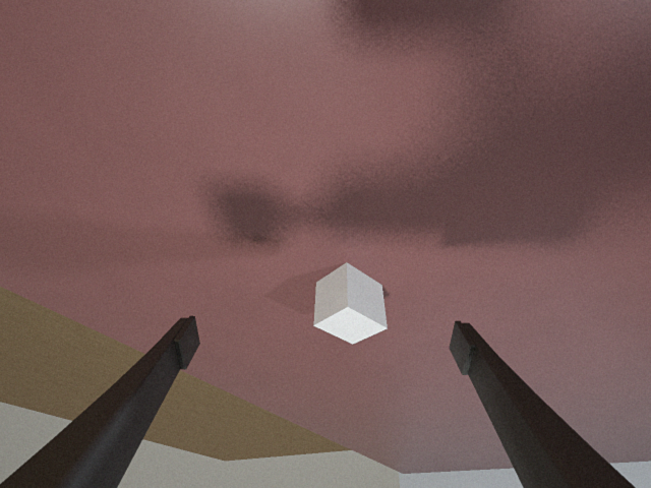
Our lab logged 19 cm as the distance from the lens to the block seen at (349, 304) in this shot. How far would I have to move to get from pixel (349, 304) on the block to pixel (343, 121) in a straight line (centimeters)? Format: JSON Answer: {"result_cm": 10.4}
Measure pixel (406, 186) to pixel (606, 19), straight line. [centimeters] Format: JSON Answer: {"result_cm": 9.3}
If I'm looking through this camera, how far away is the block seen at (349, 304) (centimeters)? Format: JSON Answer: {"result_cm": 19}
